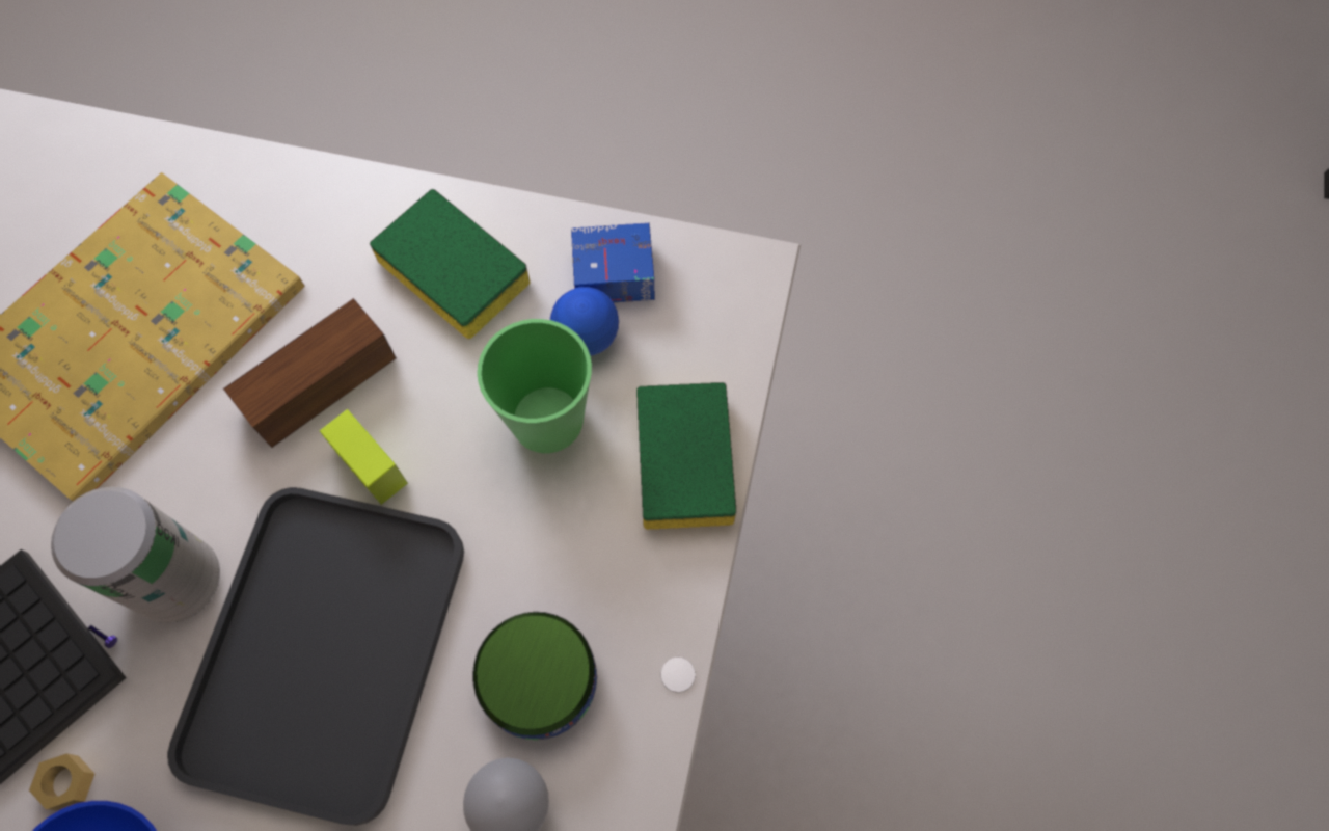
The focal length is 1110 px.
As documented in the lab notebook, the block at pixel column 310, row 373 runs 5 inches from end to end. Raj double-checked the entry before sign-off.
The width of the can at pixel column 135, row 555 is 3 inches.
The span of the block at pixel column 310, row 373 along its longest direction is 5 inches.
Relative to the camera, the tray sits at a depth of 34 inches.
